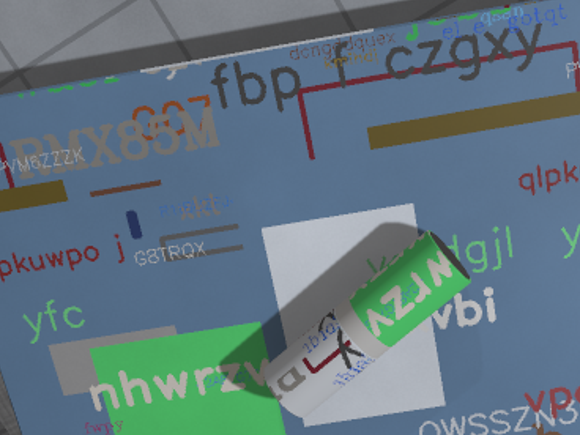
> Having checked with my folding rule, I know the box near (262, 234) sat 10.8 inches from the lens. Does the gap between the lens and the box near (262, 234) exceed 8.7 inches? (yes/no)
yes
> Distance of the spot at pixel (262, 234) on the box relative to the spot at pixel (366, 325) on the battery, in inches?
1.9 inches
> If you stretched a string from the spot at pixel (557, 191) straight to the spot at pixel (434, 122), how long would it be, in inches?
1.9 inches
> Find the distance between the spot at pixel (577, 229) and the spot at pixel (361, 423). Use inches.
4.1 inches
